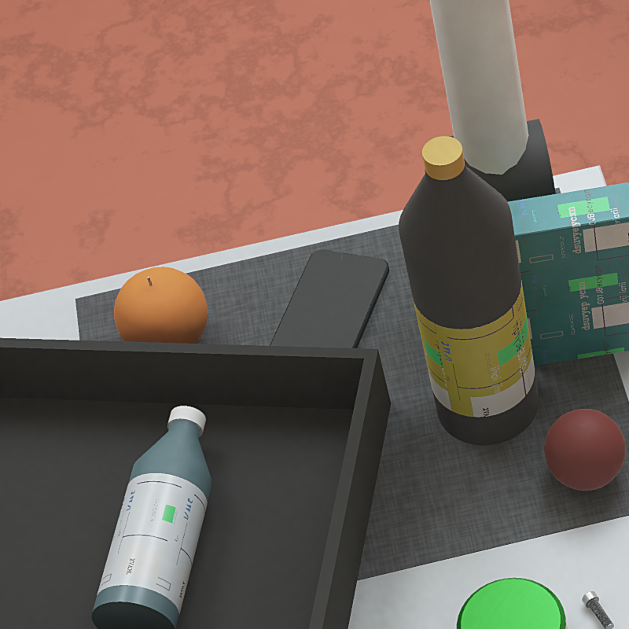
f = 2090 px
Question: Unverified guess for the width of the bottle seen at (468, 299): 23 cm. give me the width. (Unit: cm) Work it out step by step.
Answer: Depth ≈ 164.5 cm
Edges: (413, 301), (520, 279)
Size in the image = √((520 - 413)² + (301 - 279)²) = 109 px
Real size = depth · size in the image / focal length = 164.5 · 109 / 2090 = 8.6 cm
